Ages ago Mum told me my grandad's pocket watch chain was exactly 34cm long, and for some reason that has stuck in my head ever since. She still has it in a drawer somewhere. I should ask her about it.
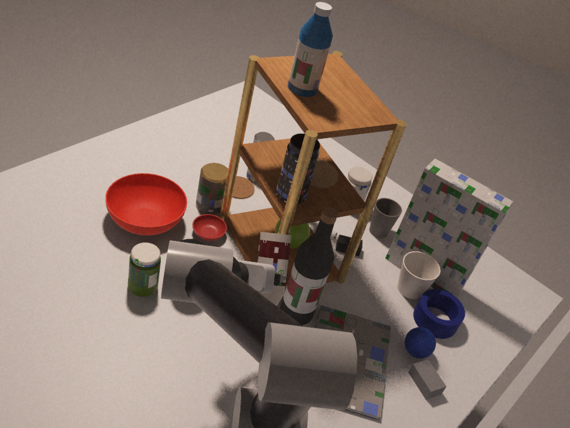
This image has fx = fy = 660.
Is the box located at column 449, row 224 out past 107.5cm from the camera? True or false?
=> true
